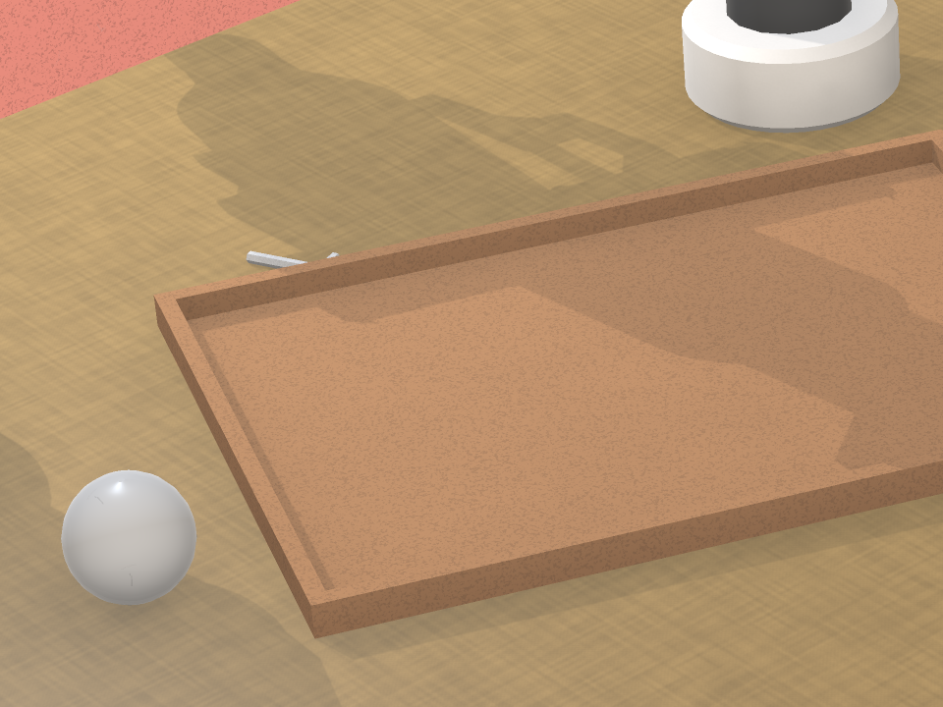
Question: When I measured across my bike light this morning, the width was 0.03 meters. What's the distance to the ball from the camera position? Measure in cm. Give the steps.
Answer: Actual span ~ 4.2 cm
Edge pixels: (61, 537), (195, 537)
Span in the image = 195 - 61 = 134 px
Focal length ~ 4300 px
Distance = focal length * actual span / span in the image = 4300 * 4.2 / 134 = 134.8 cm
